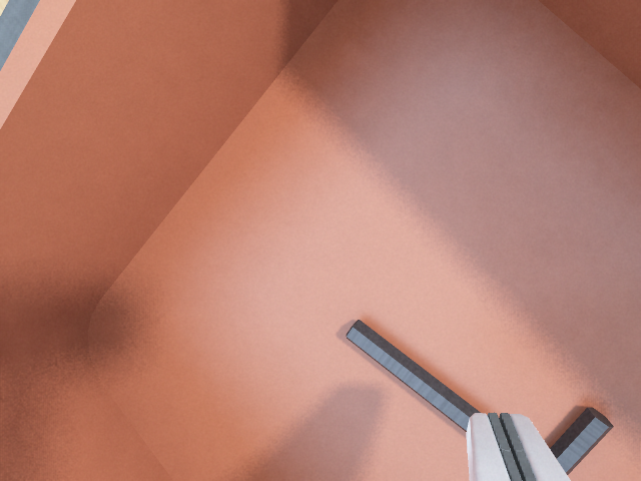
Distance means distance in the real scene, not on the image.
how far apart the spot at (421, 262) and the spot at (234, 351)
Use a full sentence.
Going straight from the spot at (421, 262) to the spot at (234, 351) covers 8 centimetres.

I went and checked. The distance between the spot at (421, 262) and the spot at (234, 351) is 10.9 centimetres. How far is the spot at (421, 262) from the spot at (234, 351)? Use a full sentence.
In the real scene, the spot at (421, 262) and the spot at (234, 351) are separated by 10.9 centimetres, point to point.

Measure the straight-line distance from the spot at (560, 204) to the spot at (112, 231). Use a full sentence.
The direct distance between the spot at (560, 204) and the spot at (112, 231) works out to 20 centimetres.

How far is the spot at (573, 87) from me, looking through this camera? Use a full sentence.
Relative to the camera, the spot at (573, 87) sits at a depth of 19.8 centimetres.

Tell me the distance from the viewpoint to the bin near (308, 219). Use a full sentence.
The bin near (308, 219) sits 24.5 centimetres from the camera.

